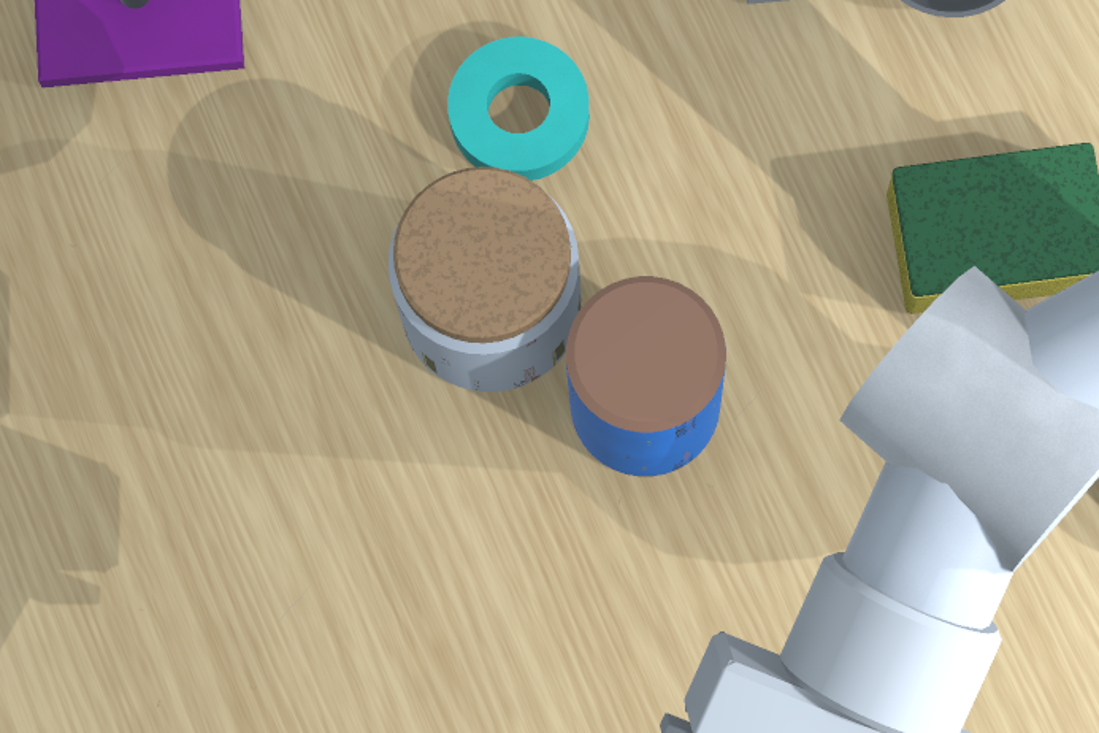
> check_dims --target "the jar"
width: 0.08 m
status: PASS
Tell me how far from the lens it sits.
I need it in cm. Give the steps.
Actual size = 8.0 cm (your figure)
Opposite edges: (396, 305), (578, 253)
Size in pixels = √((578 - 396)² + (305 - 253)²) = 189 px
Focal length ≈ 3090 px
Depth = focal length × actual size / size in pixels = 3090 × 8.0 / 189 = 130.8 cm
